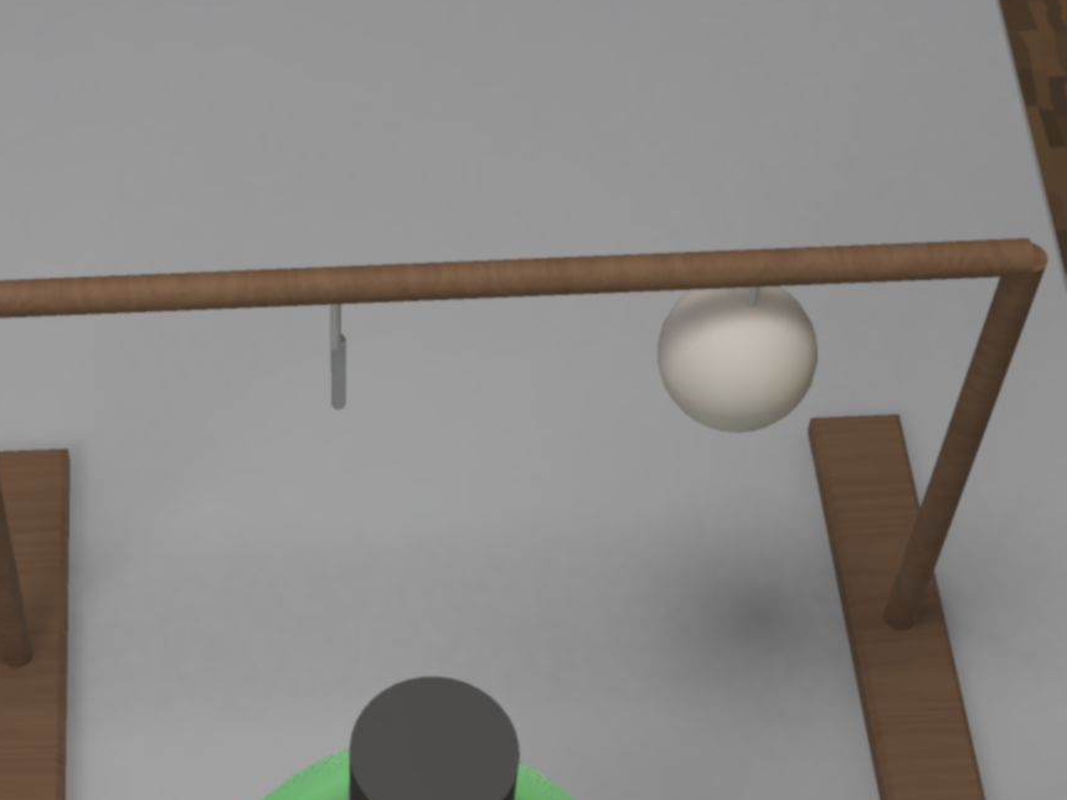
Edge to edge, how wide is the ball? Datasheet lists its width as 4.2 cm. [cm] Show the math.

Actual size = 4.2 cm (given)
There's nothing to calculate: the width is 4.2 cm.
